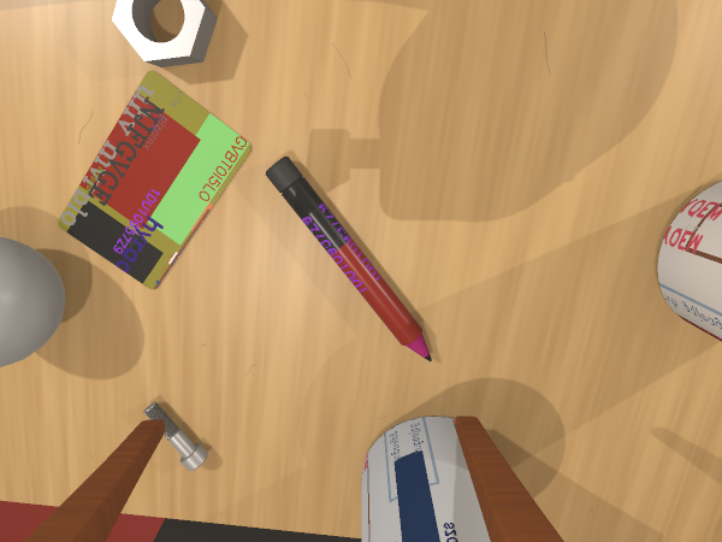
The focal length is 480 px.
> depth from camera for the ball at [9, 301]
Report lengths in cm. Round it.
18 cm
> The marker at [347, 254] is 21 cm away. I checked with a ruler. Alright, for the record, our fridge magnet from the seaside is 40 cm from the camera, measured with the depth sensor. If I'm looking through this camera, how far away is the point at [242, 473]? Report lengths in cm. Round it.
26 cm
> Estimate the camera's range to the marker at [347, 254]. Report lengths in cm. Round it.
21 cm
